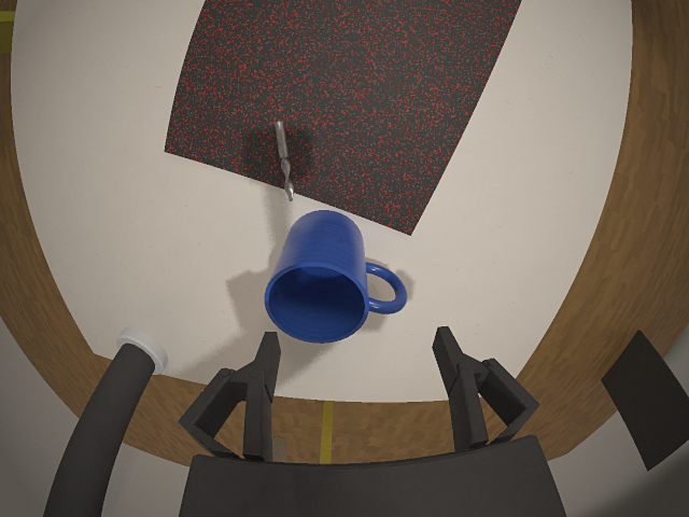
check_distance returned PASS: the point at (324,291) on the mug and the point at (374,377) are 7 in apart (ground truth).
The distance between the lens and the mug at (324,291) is 10 in.
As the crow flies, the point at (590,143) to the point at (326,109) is 10 in.
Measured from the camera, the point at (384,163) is 9 in away.
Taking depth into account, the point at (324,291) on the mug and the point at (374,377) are 7 in apart.
